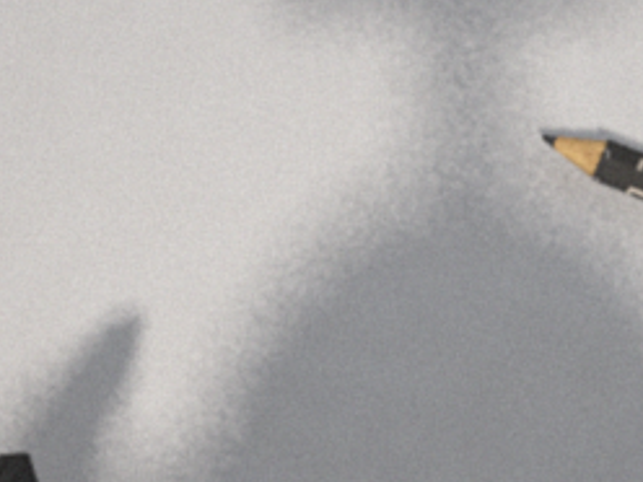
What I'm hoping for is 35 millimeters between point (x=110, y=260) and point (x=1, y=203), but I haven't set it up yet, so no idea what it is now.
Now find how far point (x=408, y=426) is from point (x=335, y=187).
51 millimeters
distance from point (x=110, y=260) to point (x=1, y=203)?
25 millimeters
